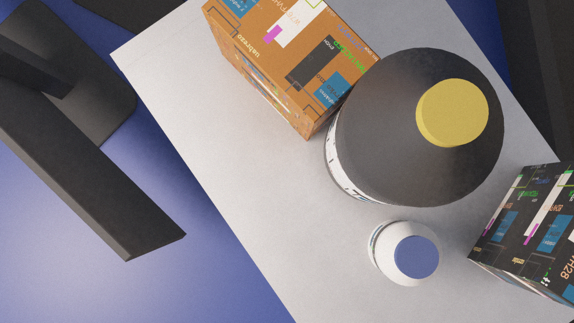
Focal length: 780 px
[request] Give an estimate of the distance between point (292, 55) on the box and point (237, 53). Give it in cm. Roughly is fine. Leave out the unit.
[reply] 6
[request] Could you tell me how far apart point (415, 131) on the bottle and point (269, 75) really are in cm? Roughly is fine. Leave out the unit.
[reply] 15
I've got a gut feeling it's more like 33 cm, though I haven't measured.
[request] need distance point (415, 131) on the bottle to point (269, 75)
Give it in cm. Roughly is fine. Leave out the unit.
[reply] 15
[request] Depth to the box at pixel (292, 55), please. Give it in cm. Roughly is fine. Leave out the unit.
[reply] 49
